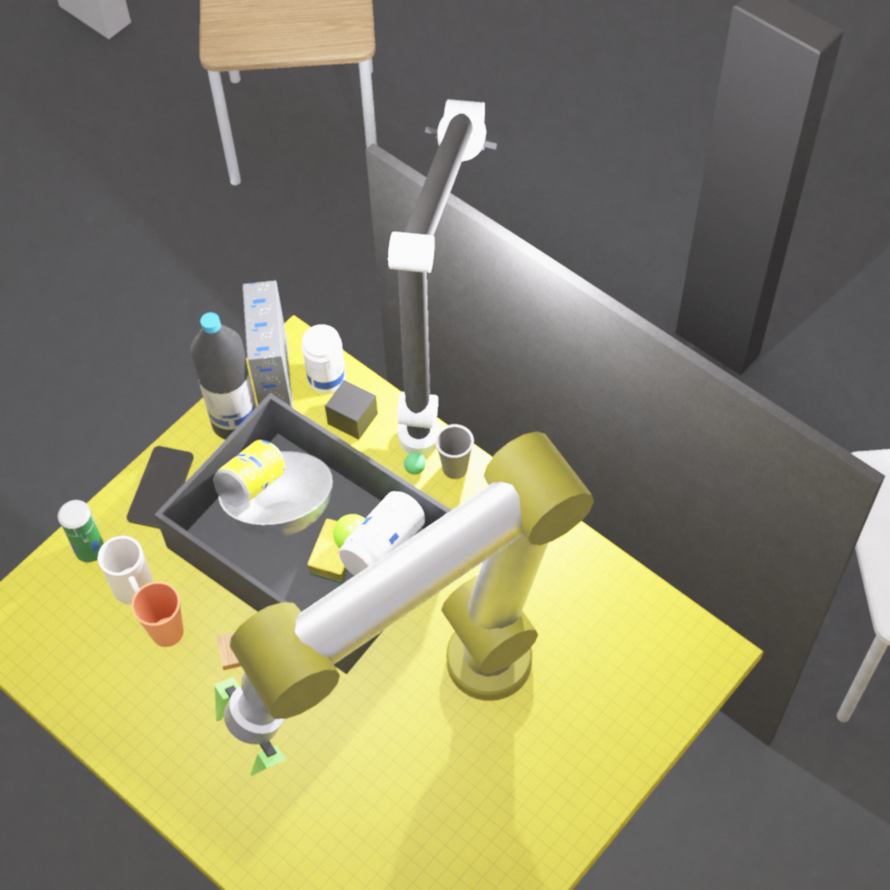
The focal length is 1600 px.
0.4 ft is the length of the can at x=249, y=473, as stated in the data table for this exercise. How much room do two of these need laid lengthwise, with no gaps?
0.8 ft.

